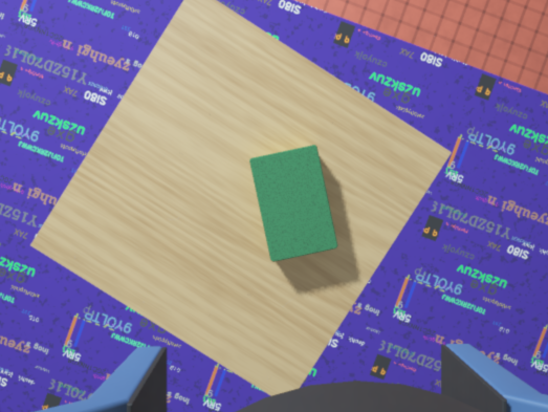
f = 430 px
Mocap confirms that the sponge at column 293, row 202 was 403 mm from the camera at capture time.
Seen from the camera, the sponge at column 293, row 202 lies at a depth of 403 mm.
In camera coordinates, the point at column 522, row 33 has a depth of 1165 mm.
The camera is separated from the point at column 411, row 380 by 446 mm.
